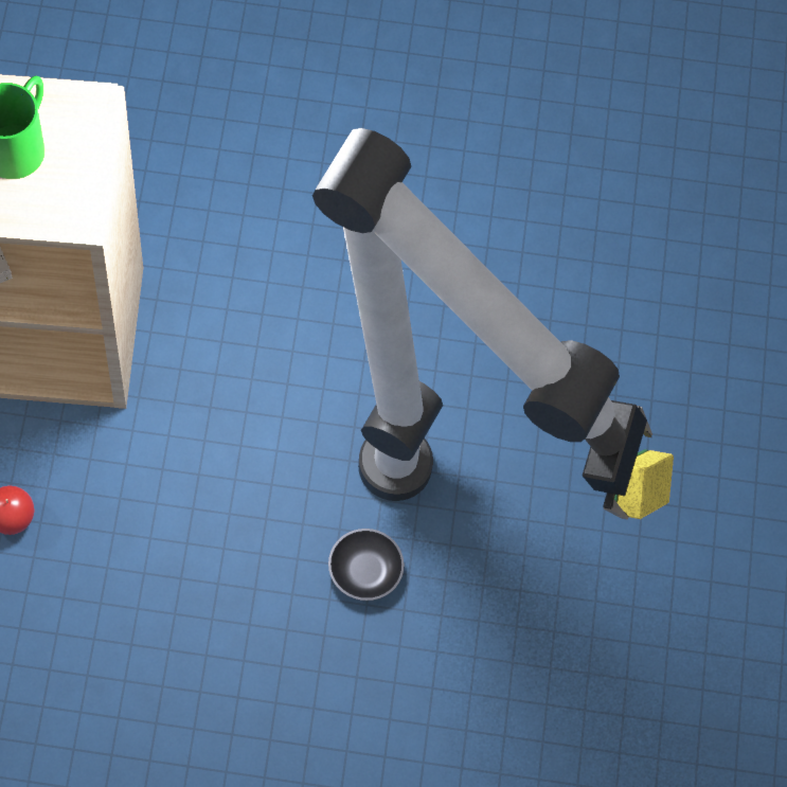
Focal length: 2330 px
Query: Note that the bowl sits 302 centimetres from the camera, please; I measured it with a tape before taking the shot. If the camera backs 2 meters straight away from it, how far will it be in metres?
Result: 5.02
